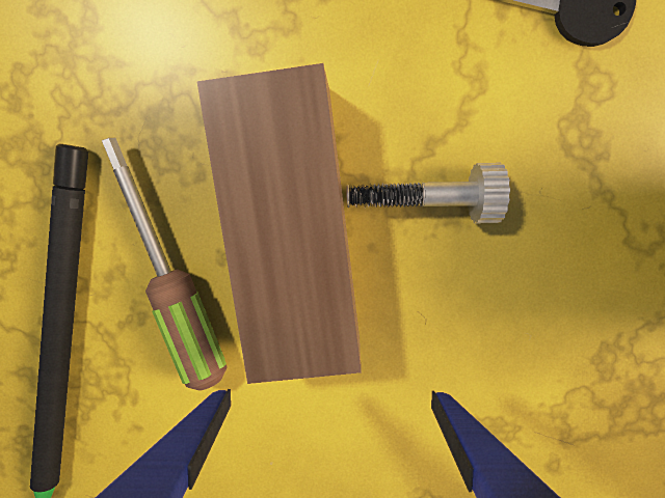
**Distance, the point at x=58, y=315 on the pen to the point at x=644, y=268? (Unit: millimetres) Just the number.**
206

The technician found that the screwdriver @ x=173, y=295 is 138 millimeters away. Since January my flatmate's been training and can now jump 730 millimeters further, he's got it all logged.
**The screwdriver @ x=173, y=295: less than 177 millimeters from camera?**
yep

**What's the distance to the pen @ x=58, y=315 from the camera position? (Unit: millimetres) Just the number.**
148

